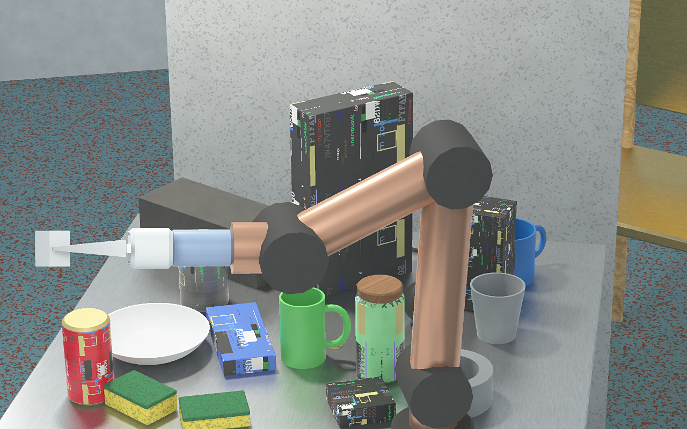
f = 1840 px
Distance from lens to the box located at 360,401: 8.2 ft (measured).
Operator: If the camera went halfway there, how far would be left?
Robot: 4.1 ft
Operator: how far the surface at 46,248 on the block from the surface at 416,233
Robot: 3.2 ft
